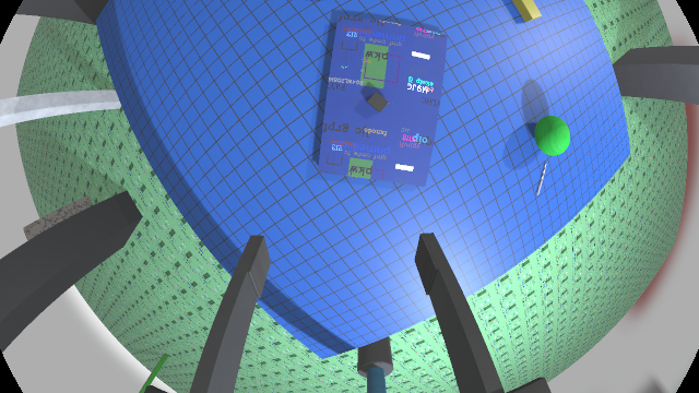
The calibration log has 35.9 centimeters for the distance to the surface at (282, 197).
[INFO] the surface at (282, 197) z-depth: 35.9 centimeters
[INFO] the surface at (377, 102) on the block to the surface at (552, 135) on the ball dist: 27.5 centimeters
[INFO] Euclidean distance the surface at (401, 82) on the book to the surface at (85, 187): 242.7 centimeters
